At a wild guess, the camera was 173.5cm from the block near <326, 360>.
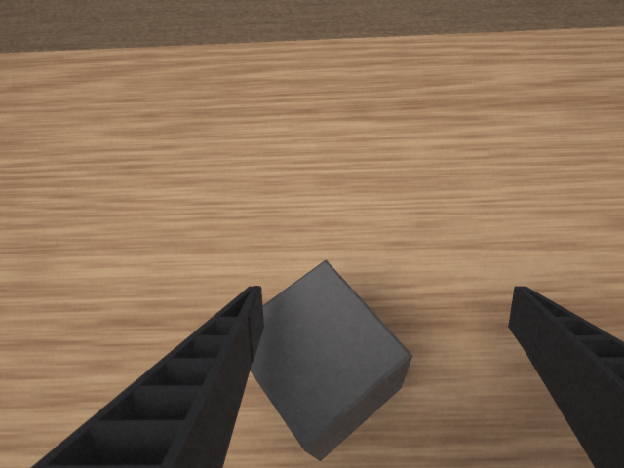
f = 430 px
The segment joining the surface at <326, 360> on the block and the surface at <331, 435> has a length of 2.7cm.
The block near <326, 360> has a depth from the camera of 14.6cm.
